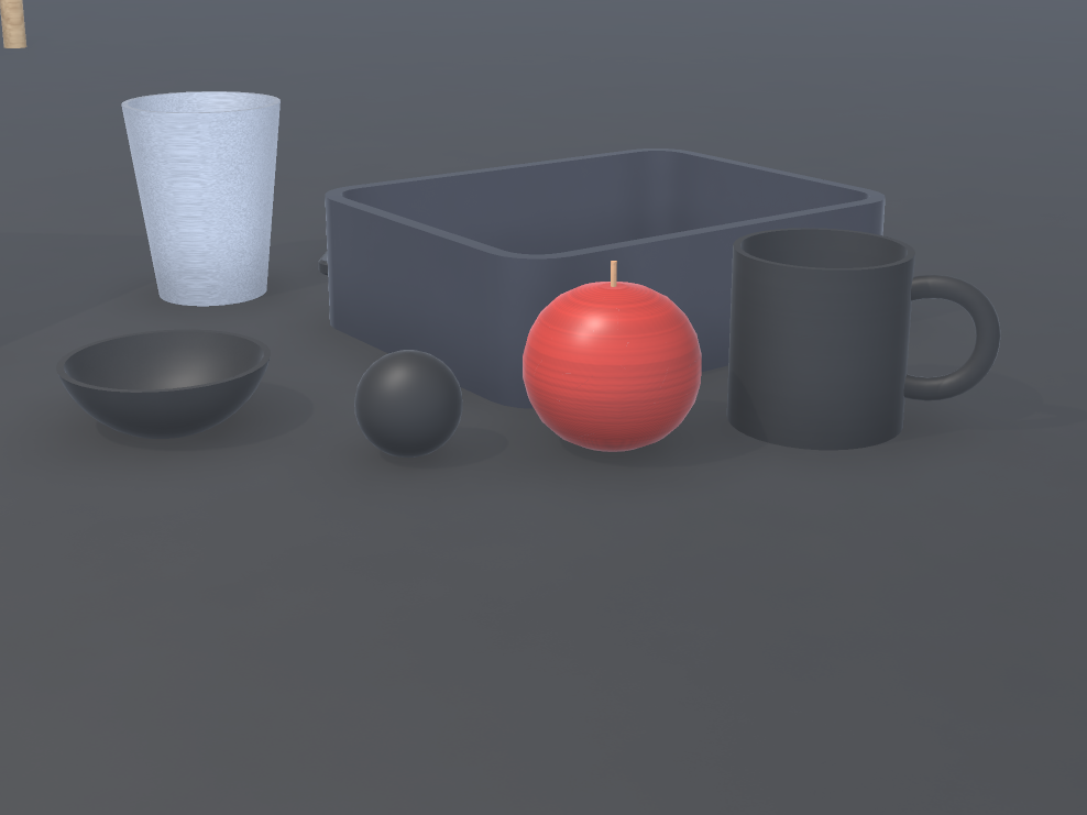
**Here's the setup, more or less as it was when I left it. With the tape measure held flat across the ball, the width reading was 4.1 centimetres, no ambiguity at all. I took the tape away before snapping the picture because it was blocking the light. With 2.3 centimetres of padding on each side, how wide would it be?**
8.7 centimetres

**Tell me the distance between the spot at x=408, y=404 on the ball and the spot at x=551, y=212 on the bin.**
30.3 centimetres

